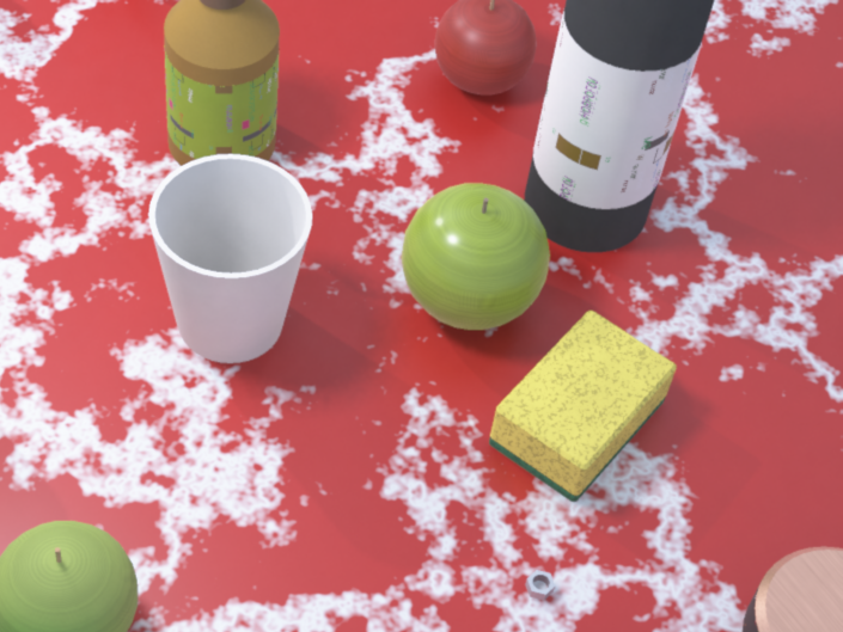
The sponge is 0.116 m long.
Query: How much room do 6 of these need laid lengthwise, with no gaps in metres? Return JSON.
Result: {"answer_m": 0.696}
